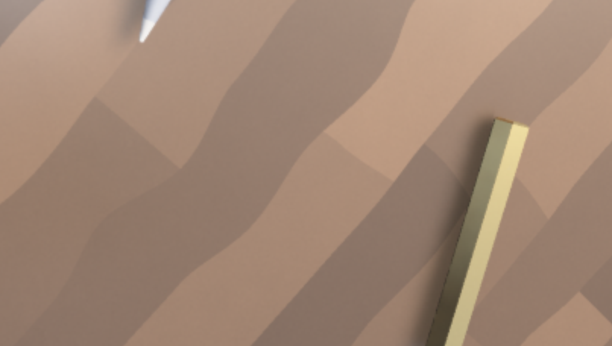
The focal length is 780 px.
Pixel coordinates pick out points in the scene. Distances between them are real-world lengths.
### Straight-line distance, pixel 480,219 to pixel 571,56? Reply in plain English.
The vector from pixel 480,219 to pixel 571,56 has a length of 45 mm.

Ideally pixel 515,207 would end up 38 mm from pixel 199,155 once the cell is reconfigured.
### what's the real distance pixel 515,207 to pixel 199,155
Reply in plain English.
Pixel 515,207 and pixel 199,155 are 80 mm apart.

